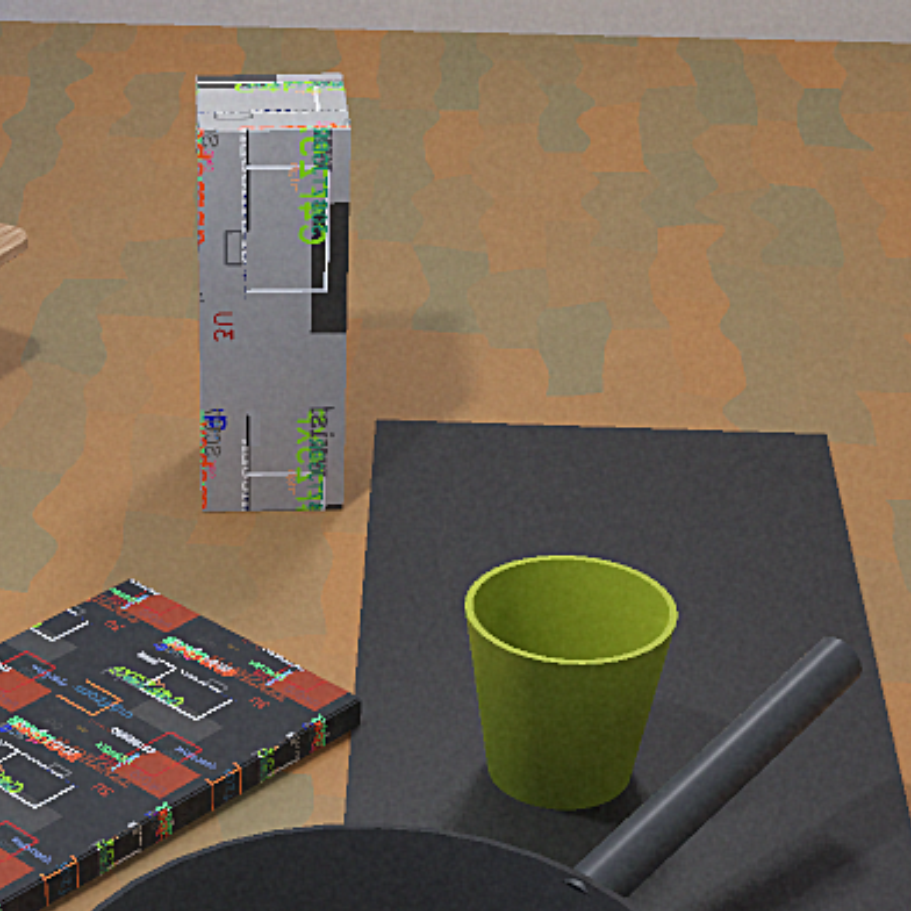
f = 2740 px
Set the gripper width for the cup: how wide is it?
72 millimetres.
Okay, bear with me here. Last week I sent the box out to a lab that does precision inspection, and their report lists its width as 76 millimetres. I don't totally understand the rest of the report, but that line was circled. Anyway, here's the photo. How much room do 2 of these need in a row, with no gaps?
152 millimetres.
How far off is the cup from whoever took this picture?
1191 millimetres.
